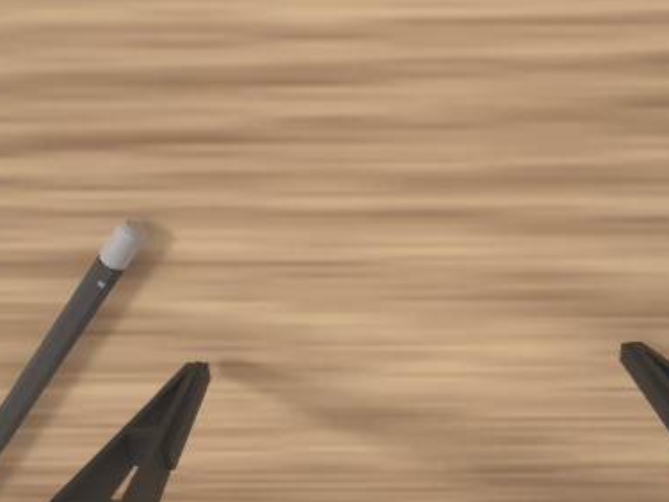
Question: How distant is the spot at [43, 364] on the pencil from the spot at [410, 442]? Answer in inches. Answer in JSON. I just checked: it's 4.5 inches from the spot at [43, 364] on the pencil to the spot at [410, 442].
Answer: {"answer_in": 4.5}

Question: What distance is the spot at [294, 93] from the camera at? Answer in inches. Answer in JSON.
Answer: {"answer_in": 6.4}

